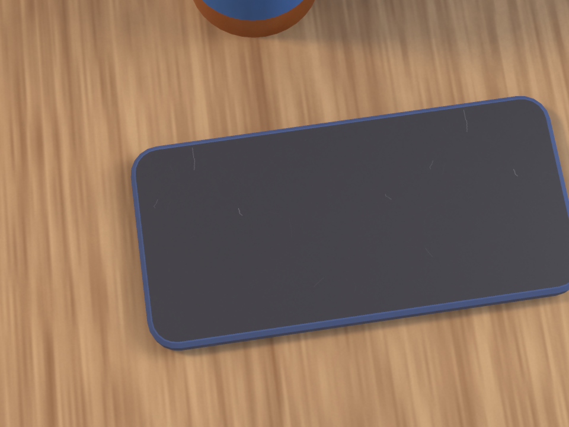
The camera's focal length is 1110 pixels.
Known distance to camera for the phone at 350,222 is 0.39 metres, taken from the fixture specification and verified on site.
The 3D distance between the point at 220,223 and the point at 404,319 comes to 0.07 metres.
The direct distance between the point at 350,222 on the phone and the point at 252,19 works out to 0.08 metres.
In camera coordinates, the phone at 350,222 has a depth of 0.39 metres.
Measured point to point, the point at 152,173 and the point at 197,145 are 0.02 metres apart.
